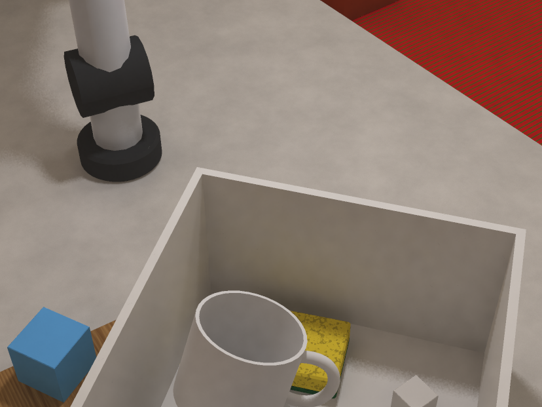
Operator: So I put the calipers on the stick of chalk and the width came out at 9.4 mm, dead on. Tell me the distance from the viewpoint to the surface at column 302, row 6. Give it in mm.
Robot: roughly 1349 mm
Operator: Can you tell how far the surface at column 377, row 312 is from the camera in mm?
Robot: roughly 870 mm
